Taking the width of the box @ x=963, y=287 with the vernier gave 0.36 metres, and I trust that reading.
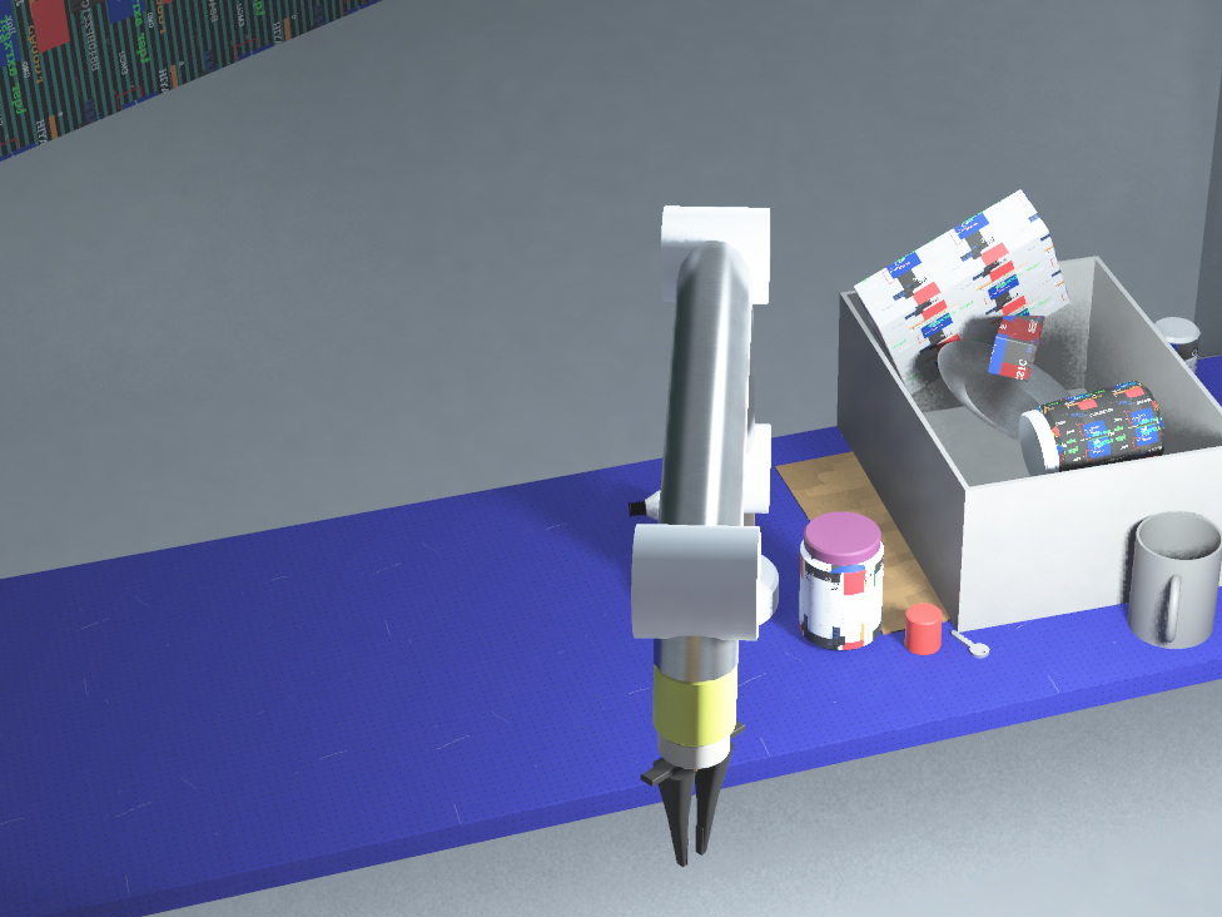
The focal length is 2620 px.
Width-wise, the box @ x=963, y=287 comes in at 0.36 metres.
